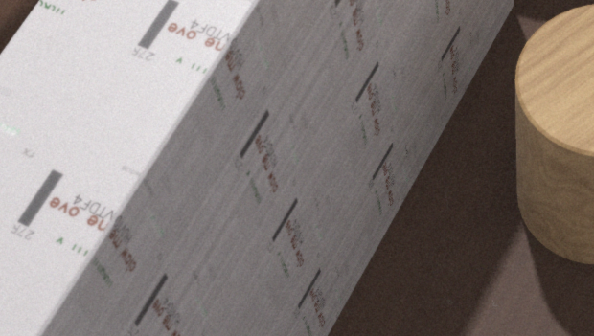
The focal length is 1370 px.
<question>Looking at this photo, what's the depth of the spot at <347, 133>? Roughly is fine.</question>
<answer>16 inches.</answer>
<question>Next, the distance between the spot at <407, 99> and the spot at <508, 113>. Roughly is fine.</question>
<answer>3 inches.</answer>
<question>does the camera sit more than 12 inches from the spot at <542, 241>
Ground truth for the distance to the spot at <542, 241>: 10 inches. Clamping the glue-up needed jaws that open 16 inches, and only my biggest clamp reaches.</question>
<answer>No.</answer>
